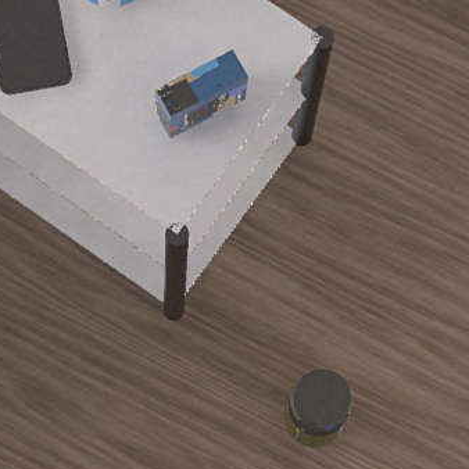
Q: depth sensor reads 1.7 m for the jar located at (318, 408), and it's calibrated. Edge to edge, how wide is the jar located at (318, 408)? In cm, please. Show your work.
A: Depth ≈ 170.0 cm, as given
Opposite edges: (290, 397), (346, 419)
Apparent span = sqrt((346 - 290)^2 + (419 - 397)^2) = 60 px
Focal length ≈ 2380 px
True span = depth * apparent span / focal length = 170.0 * 60 / 2380 = 4.3 cm
